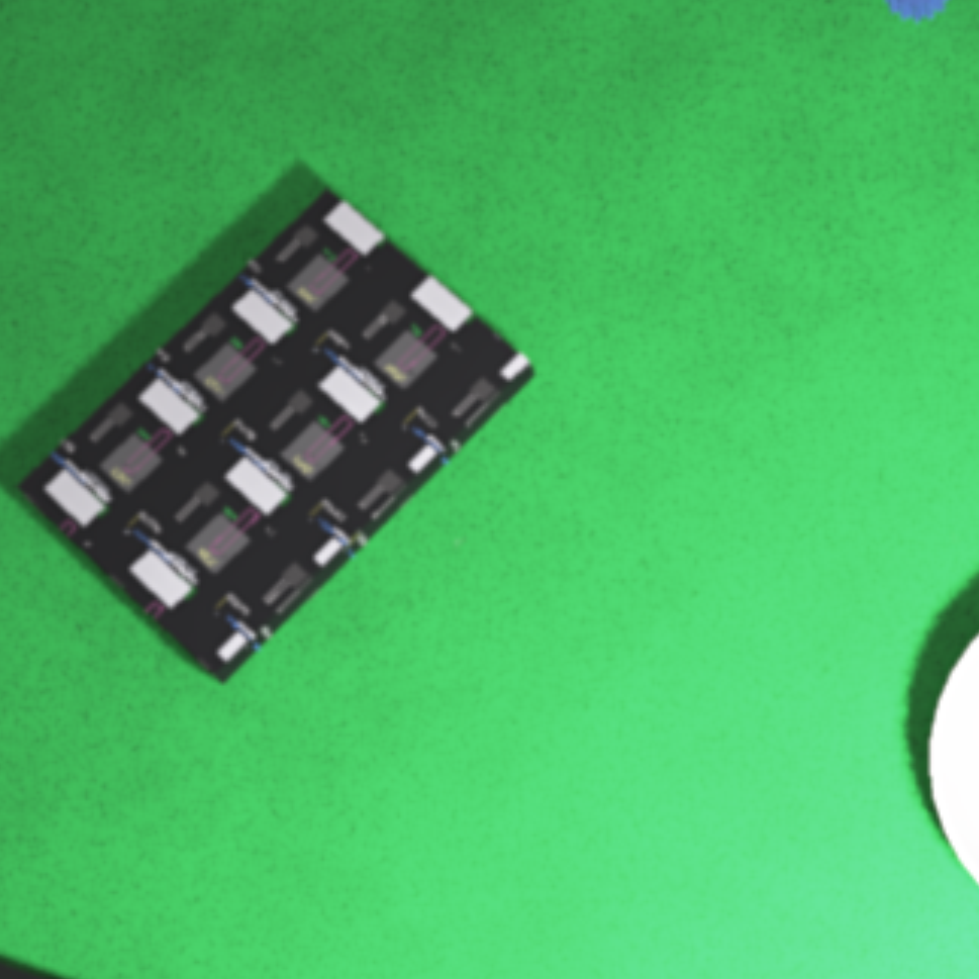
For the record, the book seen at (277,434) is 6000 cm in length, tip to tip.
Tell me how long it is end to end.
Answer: Roughly 20 cm. The 6000 cm figure must have the wrong number or unit.
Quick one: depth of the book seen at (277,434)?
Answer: 158 cm
